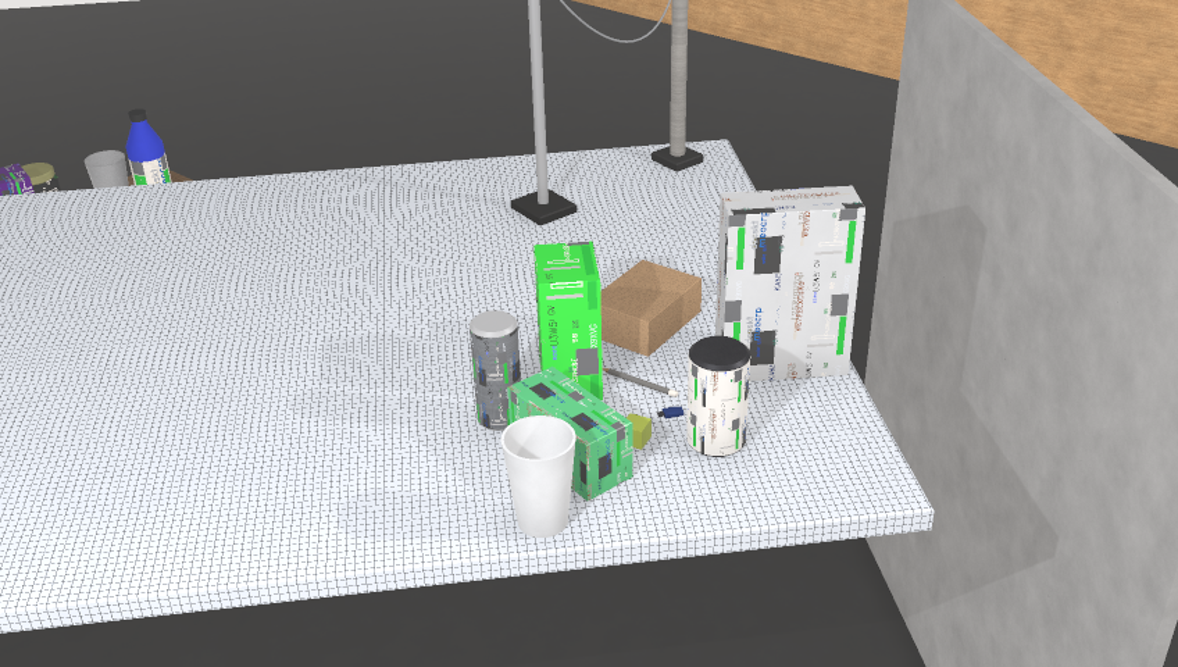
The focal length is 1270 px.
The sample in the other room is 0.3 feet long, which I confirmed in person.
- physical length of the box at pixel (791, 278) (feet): 0.8
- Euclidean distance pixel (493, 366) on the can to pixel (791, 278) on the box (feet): 1.2
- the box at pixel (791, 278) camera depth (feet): 4.7
